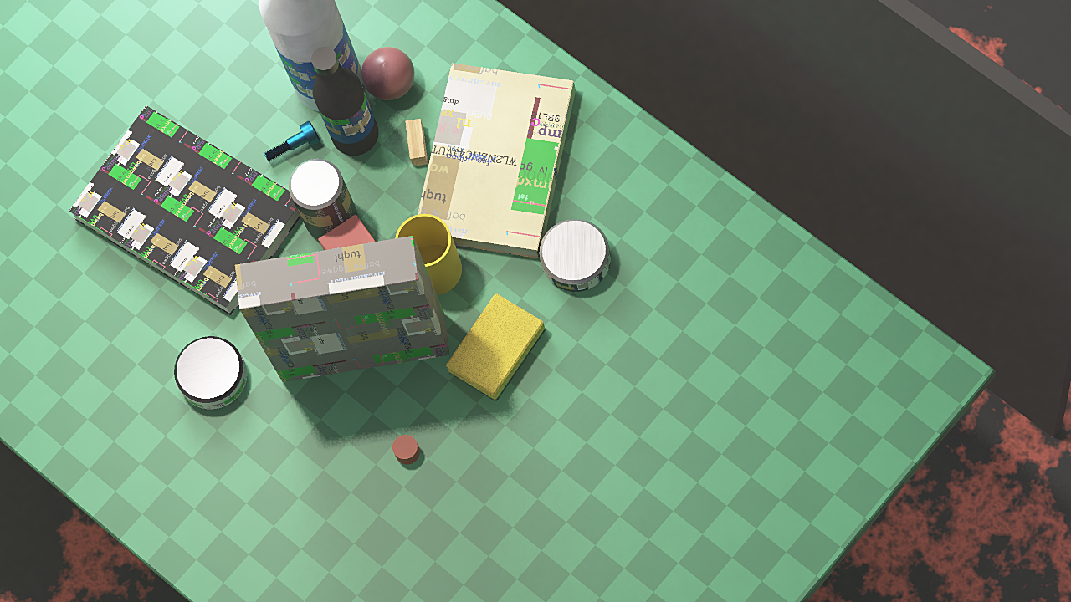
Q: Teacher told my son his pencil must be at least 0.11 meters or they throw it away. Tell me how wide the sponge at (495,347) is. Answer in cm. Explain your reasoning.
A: Depth ≈ 369.1 cm
Edges: (470, 330), (521, 365)
Size in the image = √((521 − 470)² + (365 − 330)²) = 62 px
Focal length ≈ 3070 px
Physical size = depth × size in the image / focal length = 369.1 × 62 / 3070 = 7.5 cm
